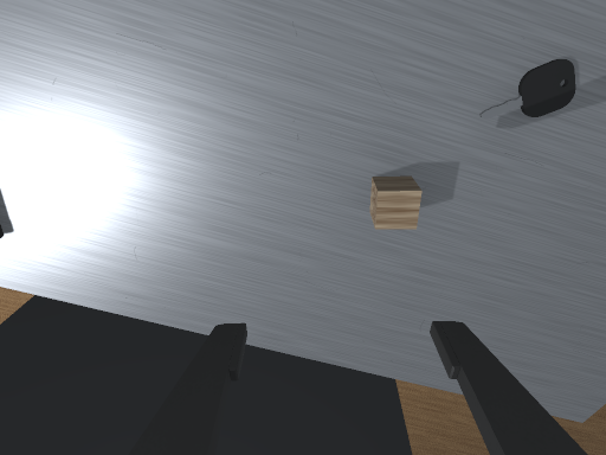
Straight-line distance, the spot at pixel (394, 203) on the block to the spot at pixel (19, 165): 24.8 centimeters.
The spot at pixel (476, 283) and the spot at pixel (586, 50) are 15.7 centimeters apart.
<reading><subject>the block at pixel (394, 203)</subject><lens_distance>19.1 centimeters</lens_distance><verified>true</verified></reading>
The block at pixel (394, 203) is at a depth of 19.1 centimeters.
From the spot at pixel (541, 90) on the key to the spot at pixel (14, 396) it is 74.1 centimeters.
